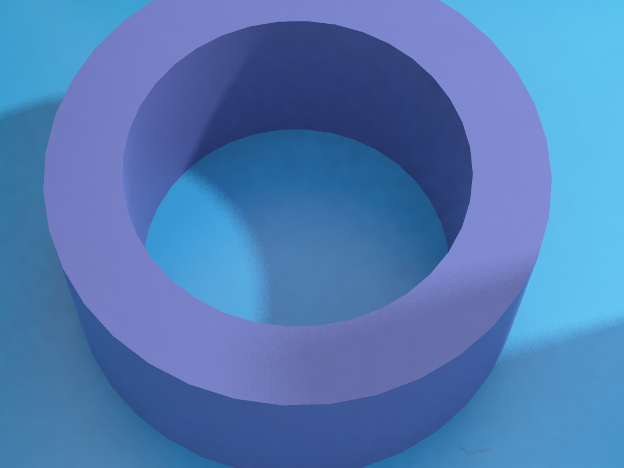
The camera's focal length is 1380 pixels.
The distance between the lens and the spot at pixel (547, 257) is 34.4 cm.
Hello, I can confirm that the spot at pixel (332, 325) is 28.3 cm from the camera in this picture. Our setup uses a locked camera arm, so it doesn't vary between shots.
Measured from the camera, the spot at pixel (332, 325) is 28.3 cm away.
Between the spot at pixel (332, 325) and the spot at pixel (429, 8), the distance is 8.3 cm.
